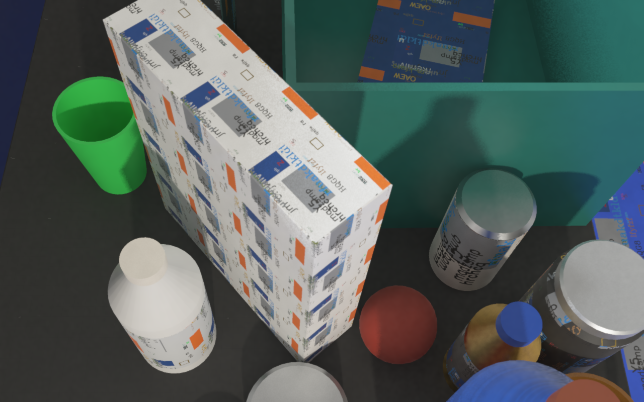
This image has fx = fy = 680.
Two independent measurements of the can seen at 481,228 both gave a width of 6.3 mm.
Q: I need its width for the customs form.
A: 6.3 mm can't be right. It looks like about 6.3 cm.
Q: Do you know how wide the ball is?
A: 6.5 cm
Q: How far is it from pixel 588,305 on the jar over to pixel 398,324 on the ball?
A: 14.8 cm
